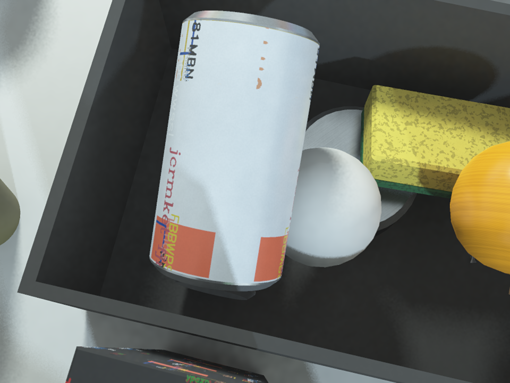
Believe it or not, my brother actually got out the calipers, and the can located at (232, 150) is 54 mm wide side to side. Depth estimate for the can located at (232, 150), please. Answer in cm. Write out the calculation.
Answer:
Actual span = 5.4 cm (as stated)
Endpoints: (165, 140), (299, 162)
Span in pixels = √((299 − 165)² + (162 − 140)²) = 136 px
Focal length ≈ 600 px
Distance = focal length × actual span ÷ span in pixels = 600 × 5.4 ÷ 136 = 23.8 cm
